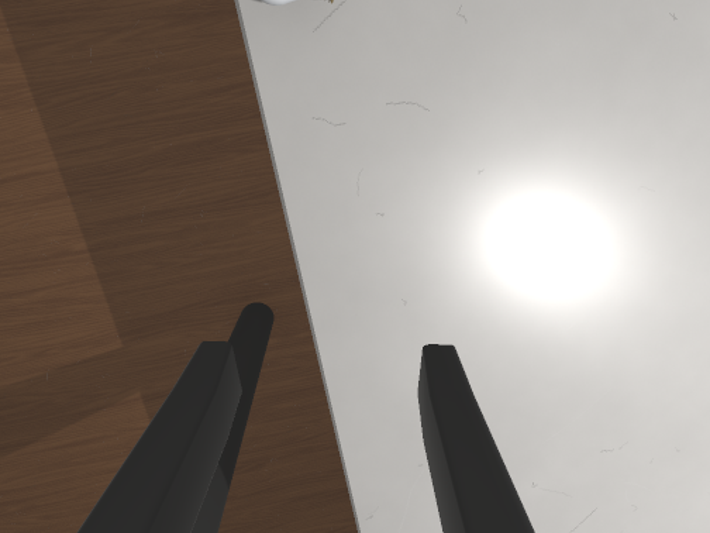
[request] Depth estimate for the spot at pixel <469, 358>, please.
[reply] It's roughly 26 cm from the lens.
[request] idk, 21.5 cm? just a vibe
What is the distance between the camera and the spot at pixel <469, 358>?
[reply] It's roughly 26 cm from the lens.
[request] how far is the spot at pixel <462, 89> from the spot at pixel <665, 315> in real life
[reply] I'd say 18.2 cm.
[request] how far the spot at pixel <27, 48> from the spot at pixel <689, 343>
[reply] 129.9 cm
